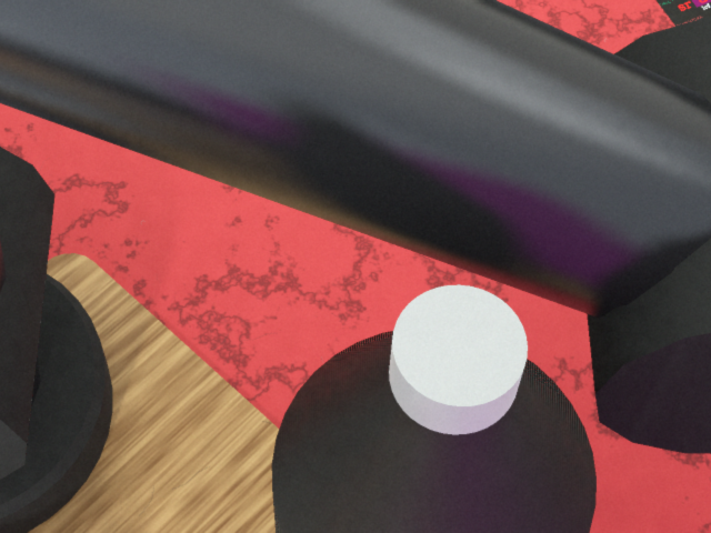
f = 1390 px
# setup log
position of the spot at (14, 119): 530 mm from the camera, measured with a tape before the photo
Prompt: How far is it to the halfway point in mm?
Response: 265 mm.

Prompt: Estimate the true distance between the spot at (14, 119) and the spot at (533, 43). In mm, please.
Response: 291 mm.

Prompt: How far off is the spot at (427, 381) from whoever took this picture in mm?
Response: 226 mm.

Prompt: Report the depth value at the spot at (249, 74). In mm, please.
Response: 261 mm.

